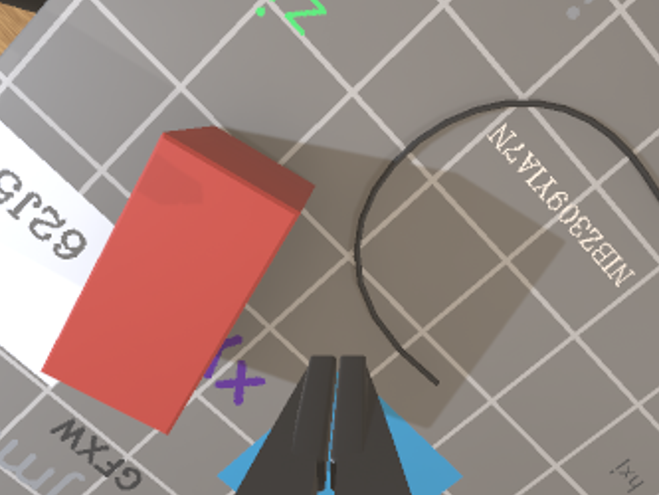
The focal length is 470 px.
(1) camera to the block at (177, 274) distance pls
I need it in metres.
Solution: 0.174 meters
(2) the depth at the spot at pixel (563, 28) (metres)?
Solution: 0.197 meters
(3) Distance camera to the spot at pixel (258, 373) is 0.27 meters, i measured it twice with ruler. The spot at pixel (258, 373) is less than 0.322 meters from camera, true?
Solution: yep
